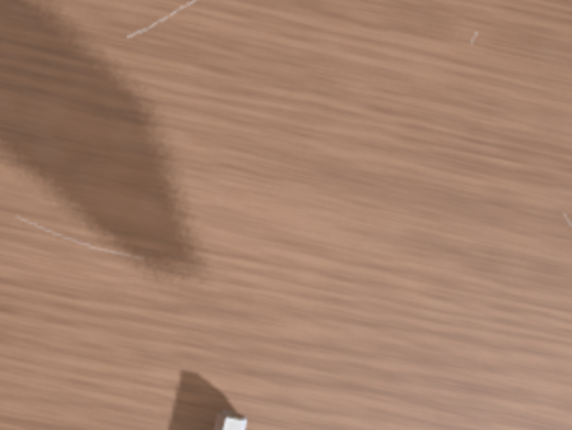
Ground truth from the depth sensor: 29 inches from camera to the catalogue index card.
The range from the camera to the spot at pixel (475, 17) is 6 inches.
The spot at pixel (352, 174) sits 6 inches from the camera.
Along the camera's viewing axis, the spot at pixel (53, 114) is 6 inches out.
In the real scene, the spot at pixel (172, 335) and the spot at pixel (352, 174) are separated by 2 inches, point to point.
